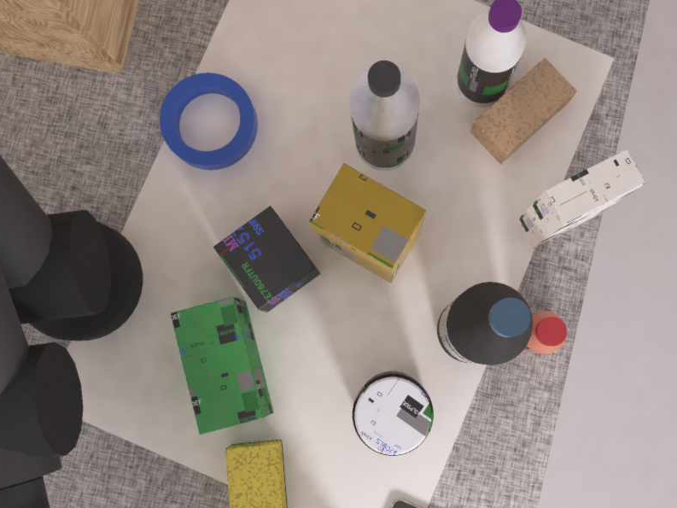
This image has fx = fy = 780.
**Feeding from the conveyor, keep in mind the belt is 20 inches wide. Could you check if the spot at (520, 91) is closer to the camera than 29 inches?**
Nope.

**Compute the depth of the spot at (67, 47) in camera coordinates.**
35 inches.

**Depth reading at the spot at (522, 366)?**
34 inches.

